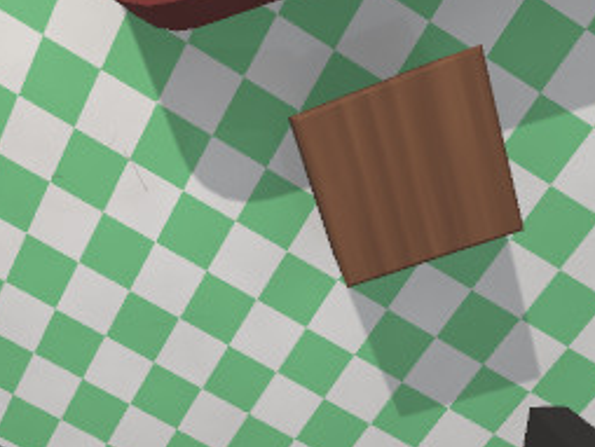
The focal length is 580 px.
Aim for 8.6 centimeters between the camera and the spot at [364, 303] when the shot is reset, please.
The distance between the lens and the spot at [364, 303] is 23.1 centimeters.
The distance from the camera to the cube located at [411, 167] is 17 centimeters.
